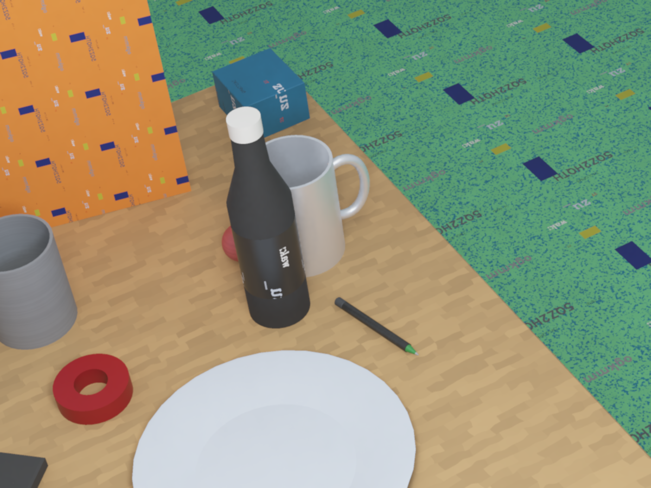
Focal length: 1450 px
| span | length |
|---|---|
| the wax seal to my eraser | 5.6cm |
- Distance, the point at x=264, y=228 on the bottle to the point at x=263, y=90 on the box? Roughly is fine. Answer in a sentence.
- Measured point to point, the point at x=264, y=228 on the bottle and the point at x=263, y=90 on the box are 33cm apart.
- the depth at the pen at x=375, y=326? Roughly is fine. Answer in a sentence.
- The camera is separated from the pen at x=375, y=326 by 136cm.
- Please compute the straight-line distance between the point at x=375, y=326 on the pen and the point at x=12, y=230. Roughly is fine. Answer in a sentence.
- A straight line from the point at x=375, y=326 on the pen to the point at x=12, y=230 would be 36cm long.
